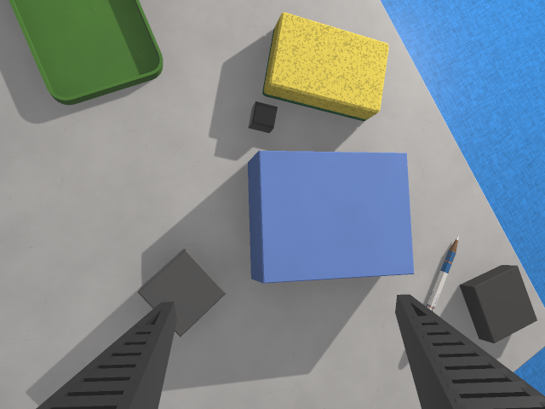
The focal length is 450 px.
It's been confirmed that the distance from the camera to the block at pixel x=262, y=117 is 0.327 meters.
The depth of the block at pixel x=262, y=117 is 0.327 meters.
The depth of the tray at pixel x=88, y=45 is 0.318 meters.
